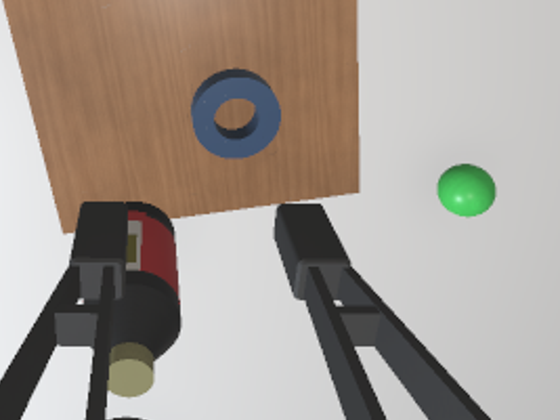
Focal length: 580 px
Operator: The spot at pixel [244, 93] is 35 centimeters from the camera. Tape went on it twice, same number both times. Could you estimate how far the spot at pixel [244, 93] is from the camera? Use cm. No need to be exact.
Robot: 35 centimeters from the camera.
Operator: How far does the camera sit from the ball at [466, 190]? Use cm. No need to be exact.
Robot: That's 40 centimeters.
